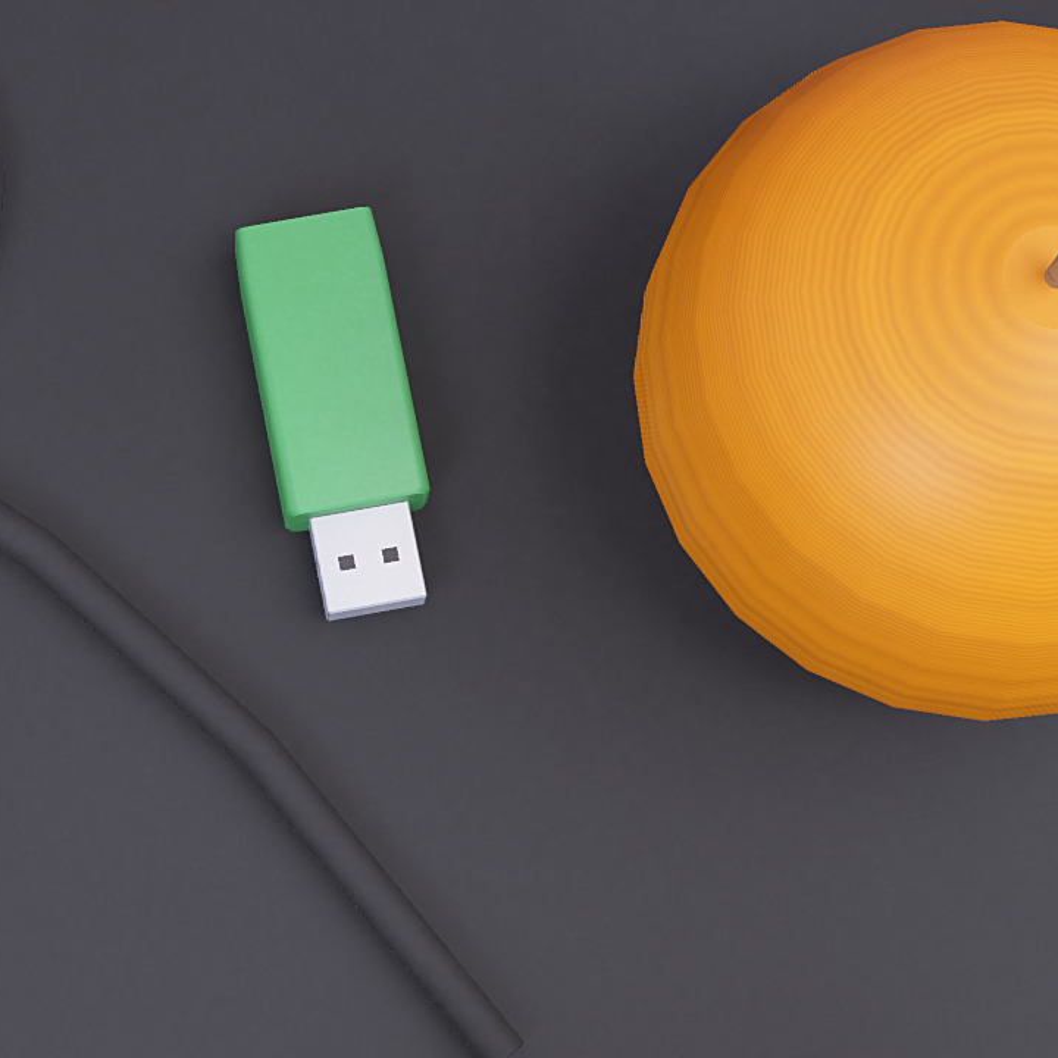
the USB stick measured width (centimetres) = 2
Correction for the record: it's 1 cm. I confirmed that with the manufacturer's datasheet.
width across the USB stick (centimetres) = 1
